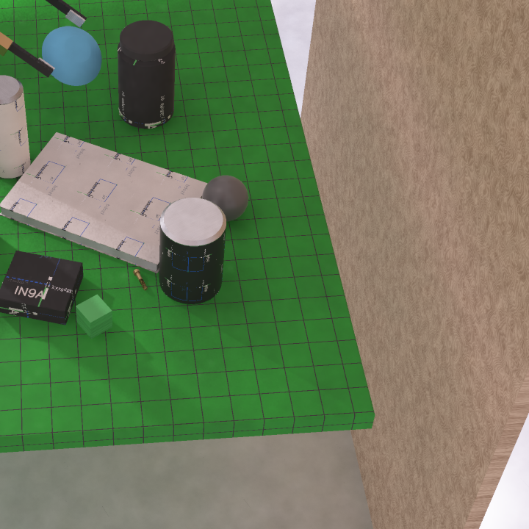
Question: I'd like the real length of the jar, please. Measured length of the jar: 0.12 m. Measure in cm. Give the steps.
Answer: True size ≈ 12.0 cm (given)
So the length is 12.0 cm.
